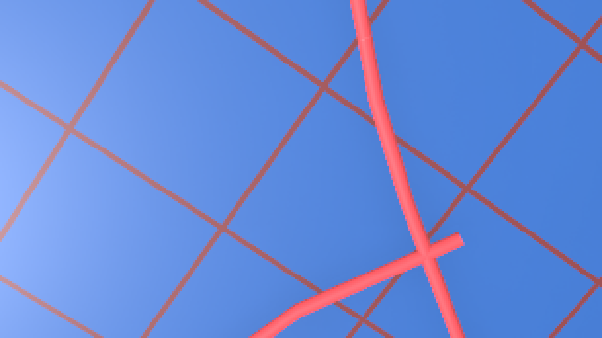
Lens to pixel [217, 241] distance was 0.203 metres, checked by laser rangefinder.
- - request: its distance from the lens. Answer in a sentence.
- Relative to the camera, pixel [217, 241] sits at a depth of 0.203 metres.
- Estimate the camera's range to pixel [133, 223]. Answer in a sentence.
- Measured from the camera, pixel [133, 223] is 0.202 metres away.
